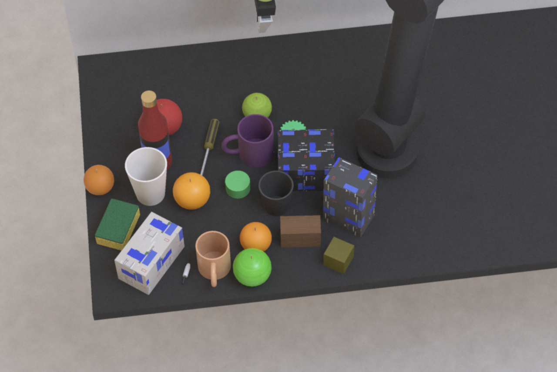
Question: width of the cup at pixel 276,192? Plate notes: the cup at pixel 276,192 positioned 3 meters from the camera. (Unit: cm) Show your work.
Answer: Distance = 300.0 cm (your figure)
Edges: (260, 193), (291, 193)
Apparent span = 291 - 260 = 31 px
Focal length ≈ 1490 px
Physical span = distance × apparent span / focal length = 300.0 × 31 / 1490 = 6.2 cm
